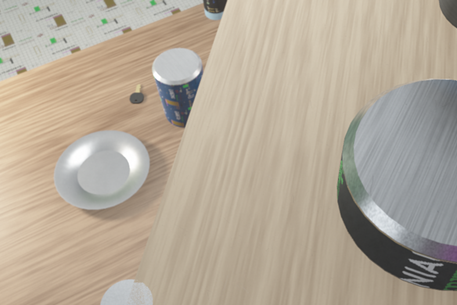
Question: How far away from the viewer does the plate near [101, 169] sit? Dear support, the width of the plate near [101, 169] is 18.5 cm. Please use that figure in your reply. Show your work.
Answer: True span ≈ 18.5 cm (from the question)
Edges: (58, 191), (145, 148)
Apparent span = √((145 - 58)² + (191 - 148)²) = 97 px
Focal length ≈ 550 px
Distance = focal length × true span / apparent span = 550 × 18.5 / 97 = 104.9 cm
